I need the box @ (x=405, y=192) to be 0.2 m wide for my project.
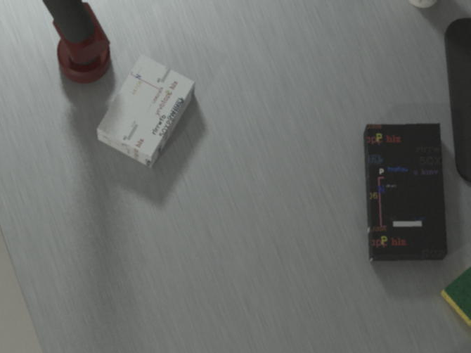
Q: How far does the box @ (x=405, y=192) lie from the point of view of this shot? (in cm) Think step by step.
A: Real span ≈ 9.5 cm
Edges: (366, 193), (443, 190)
Span in pixels = √((443 − 366)² + (193 − 190)²) = 77 px
Focal length ≈ 1650 px
Distance from the camera = focal length × real span ÷ span in pixels = 1650 × 9.5 ÷ 77 = 203.6 cm
